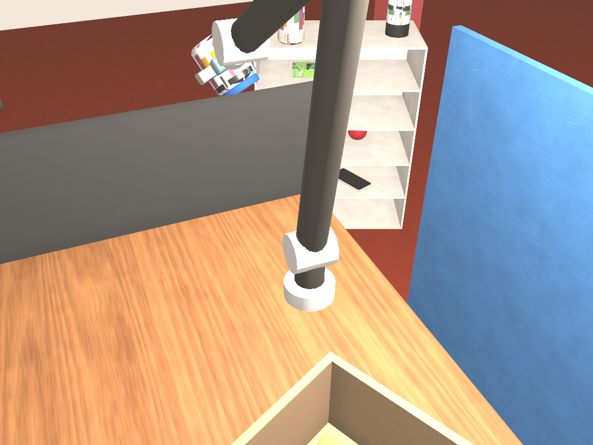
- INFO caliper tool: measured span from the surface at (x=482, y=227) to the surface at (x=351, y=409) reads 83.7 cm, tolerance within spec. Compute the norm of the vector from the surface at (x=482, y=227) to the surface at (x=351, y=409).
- 83.7 cm
